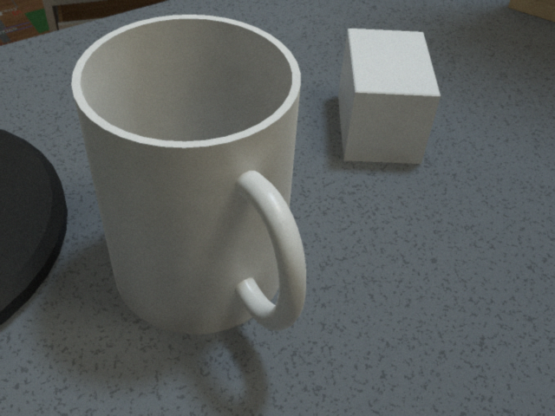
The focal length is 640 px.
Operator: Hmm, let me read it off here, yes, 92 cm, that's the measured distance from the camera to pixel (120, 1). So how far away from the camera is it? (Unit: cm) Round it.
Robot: 92
